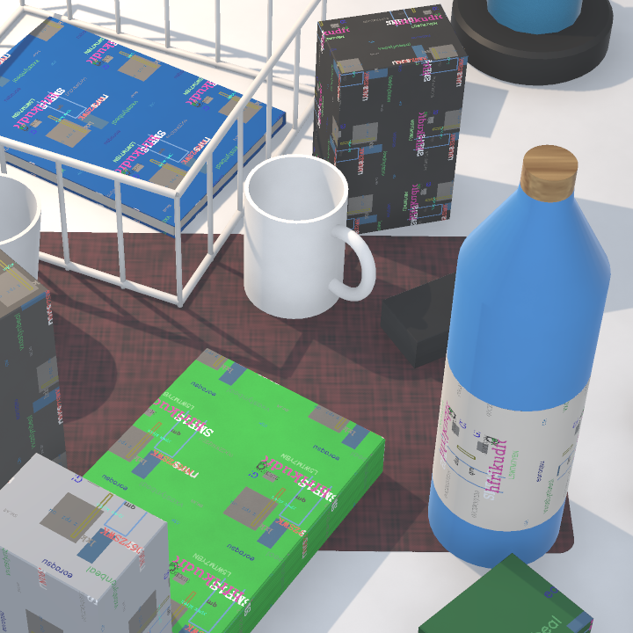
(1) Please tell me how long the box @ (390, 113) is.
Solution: 17 centimeters
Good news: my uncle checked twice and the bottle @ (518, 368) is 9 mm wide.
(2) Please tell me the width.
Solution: It looks closer to 9 centimeters, so I'd double-check that 9 mm.
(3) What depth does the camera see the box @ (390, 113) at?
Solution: 135 centimeters
